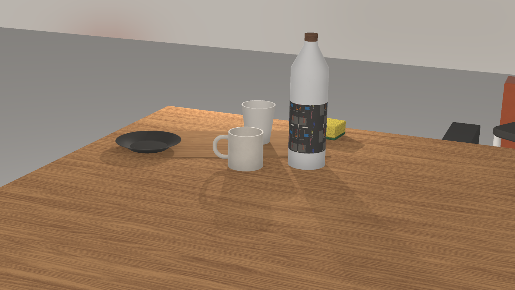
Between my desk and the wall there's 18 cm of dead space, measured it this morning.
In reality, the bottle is 9 cm wide.
